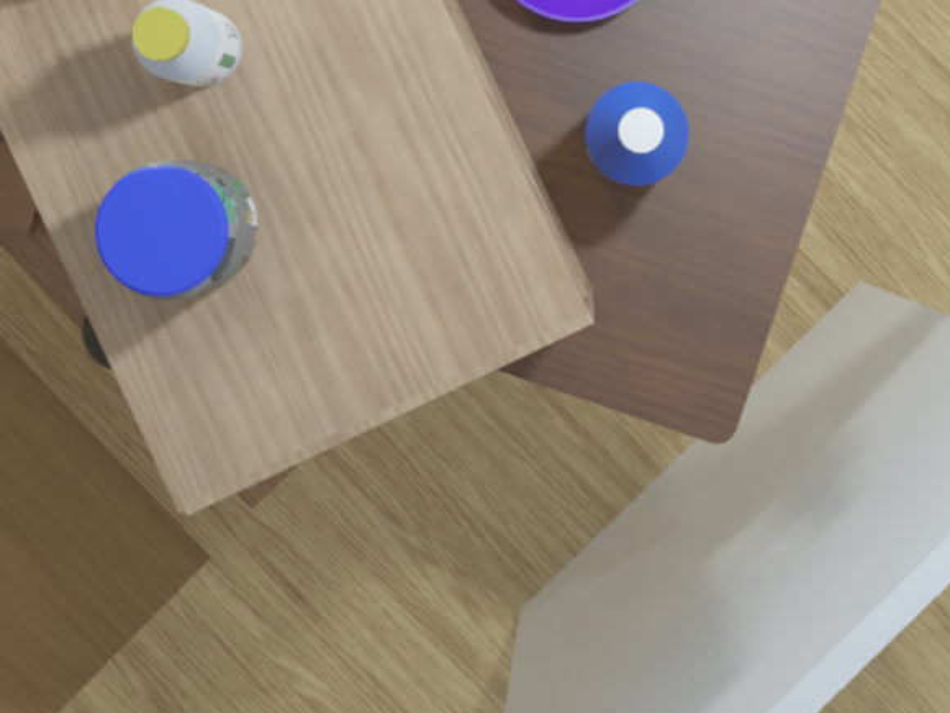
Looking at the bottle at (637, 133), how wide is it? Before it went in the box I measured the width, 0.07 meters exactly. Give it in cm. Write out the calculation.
Actual size ≈ 7.0 cm (from the question)
So the width is 7.0 cm.
